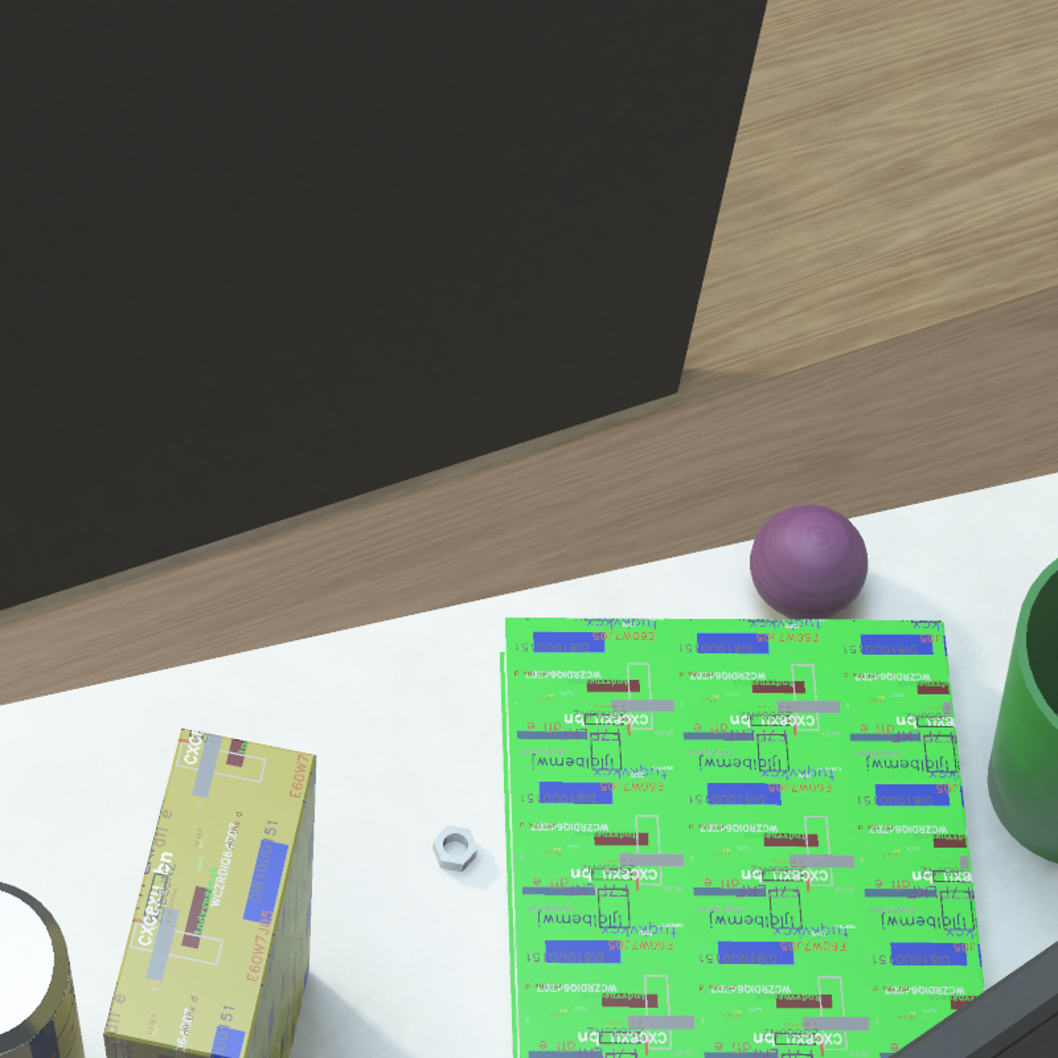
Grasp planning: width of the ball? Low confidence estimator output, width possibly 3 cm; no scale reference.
3.9 cm
